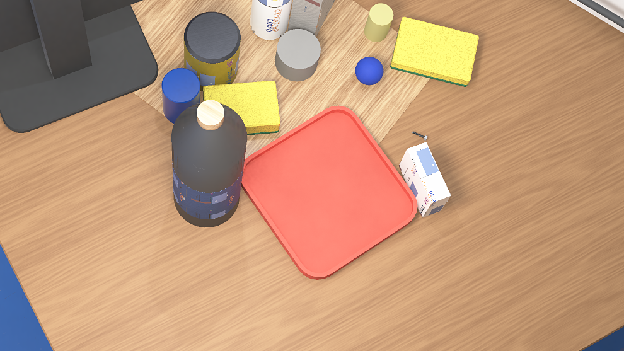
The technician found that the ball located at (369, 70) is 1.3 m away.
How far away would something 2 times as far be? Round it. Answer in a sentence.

That would be 2.6 m.

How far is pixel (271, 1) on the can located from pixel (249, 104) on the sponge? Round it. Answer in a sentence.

Measured point to point, pixel (271, 1) on the can and pixel (249, 104) on the sponge are 0.1 m apart.

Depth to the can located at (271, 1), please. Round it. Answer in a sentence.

Relative to the camera, the can located at (271, 1) sits at a depth of 1.2 m.

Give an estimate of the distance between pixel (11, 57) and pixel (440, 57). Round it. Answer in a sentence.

A string stretched from pixel (11, 57) to pixel (440, 57) would measure 0.5 m.

